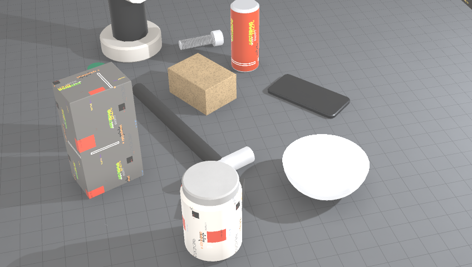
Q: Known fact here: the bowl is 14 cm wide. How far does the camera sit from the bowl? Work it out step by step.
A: Physical span = 14.0 cm (your figure)
Edges: (283, 167), (369, 167)
Span in the image = 369 - 283 = 86 px
Focal length ~ 660 px
Distance = focal length * physical span / span in the image = 660 * 14.0 / 86 = 107.4 cm
